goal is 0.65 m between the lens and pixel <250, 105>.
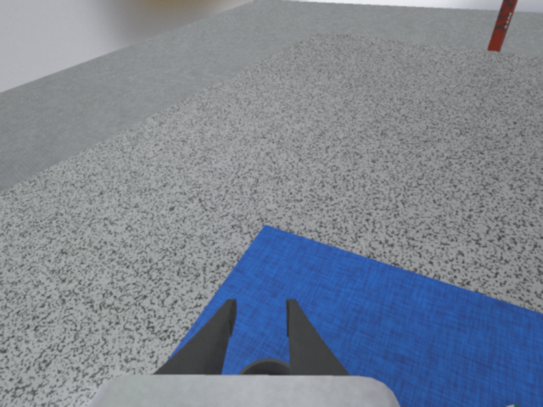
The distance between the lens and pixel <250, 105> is 0.862 m.
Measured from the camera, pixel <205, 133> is 0.779 m away.
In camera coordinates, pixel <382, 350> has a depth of 0.359 m.
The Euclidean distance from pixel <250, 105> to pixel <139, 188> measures 0.385 m.
